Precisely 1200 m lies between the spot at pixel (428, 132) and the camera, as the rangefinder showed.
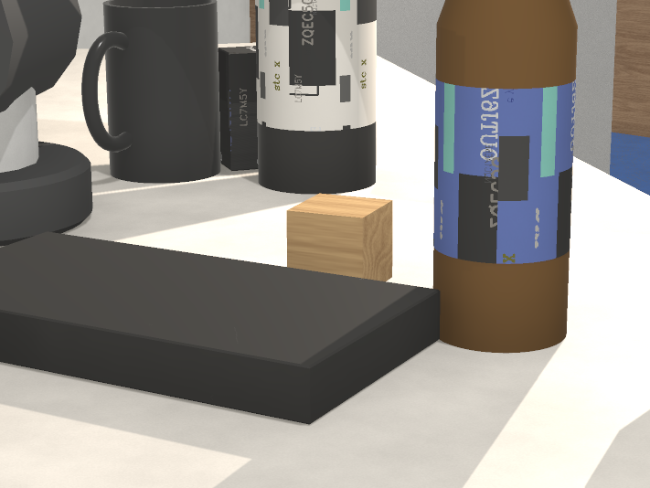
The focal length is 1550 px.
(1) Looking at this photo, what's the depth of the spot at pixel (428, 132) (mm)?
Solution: About 1164 mm, going by the photo. Is 1200 m a typo?
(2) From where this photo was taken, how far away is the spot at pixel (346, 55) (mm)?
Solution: ~948 mm
